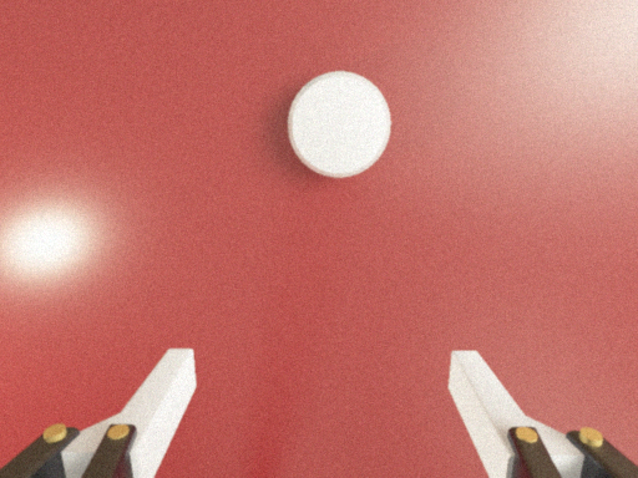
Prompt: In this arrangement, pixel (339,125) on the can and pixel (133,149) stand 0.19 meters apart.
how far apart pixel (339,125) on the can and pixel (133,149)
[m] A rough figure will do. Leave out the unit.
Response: 0.19

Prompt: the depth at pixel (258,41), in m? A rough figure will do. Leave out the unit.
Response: 0.37

